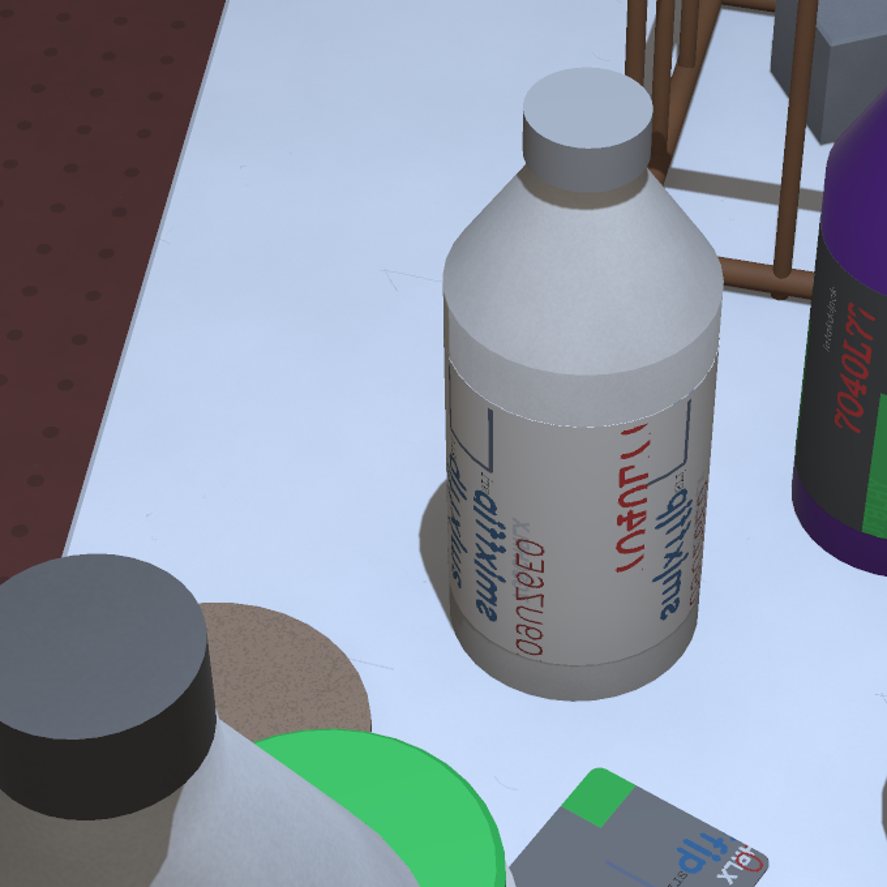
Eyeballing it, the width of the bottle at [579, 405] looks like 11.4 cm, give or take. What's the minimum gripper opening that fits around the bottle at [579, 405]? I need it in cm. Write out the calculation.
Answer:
Distance from the camera: about 67.5 cm
Edges: (445, 384), (715, 384)
Size in pixels = 715 - 445 = 270 px
Focal length: about 2750 px
True size = distance from the camera * size in pixels / focal length = 67.5 * 270 / 2750 = 6.6 cm
